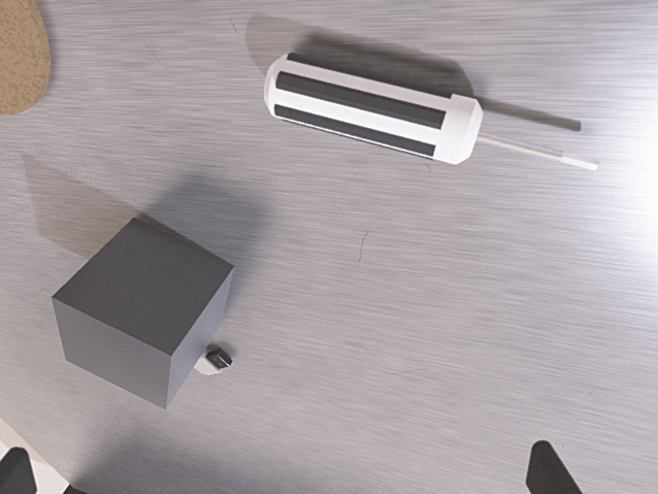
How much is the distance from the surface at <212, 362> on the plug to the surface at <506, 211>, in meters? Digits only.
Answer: 0.206
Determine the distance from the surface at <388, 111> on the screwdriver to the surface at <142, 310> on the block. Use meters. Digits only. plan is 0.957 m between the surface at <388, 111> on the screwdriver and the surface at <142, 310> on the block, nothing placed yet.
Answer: 0.138
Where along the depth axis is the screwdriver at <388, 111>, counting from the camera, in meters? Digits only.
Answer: 0.136
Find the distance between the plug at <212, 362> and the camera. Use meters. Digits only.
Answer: 0.298
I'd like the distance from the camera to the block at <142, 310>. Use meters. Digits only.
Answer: 0.208
